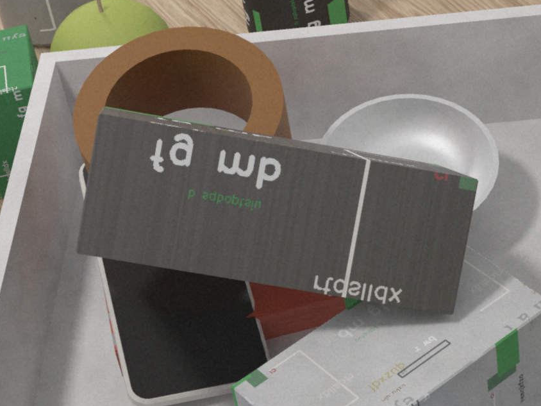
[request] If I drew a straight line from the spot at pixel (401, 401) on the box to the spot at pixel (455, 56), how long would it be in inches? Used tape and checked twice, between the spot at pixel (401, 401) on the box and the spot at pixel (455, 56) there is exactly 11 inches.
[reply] In the real scene, the spot at pixel (401, 401) on the box and the spot at pixel (455, 56) are separated by 11 inches, point to point.
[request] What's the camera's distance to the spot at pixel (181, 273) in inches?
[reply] The z-distance from the camera to the spot at pixel (181, 273) is 31.7 inches.
